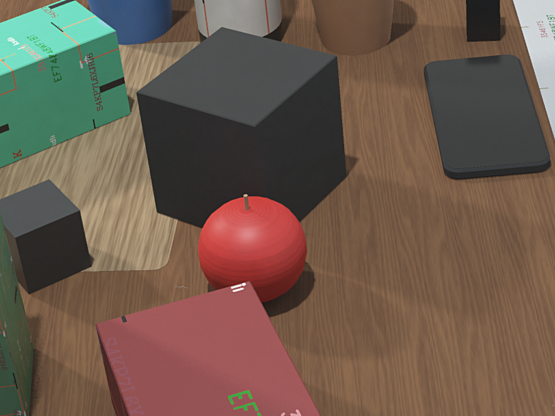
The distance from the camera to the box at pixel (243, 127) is 91.1 centimetres.
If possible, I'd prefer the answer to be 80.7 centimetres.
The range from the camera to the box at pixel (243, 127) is 91.1 centimetres.
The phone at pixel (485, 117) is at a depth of 105.1 centimetres.
